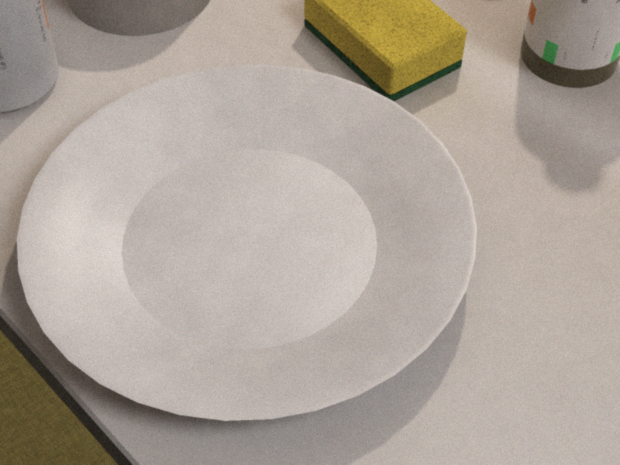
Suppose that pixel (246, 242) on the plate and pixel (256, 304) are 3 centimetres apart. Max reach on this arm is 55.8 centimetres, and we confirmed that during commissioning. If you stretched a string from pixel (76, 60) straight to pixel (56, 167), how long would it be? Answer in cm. I get 8.3 centimetres.
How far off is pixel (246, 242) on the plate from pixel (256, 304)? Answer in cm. It comes to 3 centimetres.
